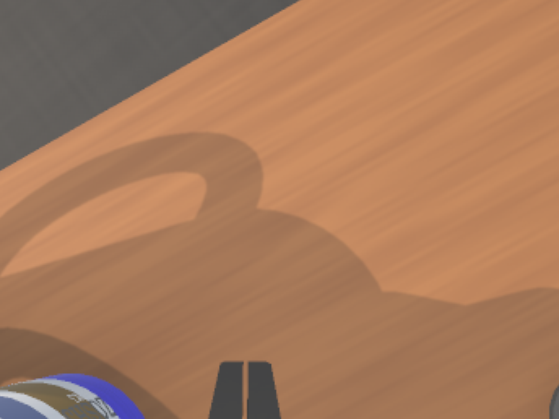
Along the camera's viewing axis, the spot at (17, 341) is 19.4 centimetres out.
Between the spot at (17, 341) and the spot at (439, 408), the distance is 11 centimetres.
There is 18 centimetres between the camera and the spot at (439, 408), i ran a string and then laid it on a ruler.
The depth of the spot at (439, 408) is 18 centimetres.
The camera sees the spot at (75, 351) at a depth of 19.3 centimetres.
